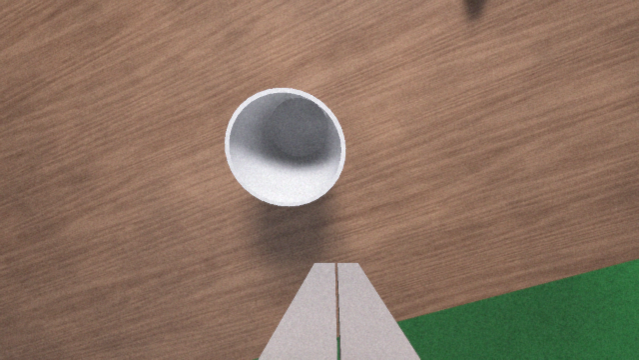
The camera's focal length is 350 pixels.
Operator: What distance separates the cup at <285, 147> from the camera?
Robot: Around 0.331 metres
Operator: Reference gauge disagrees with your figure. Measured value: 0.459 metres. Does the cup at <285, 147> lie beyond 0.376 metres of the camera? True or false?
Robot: True
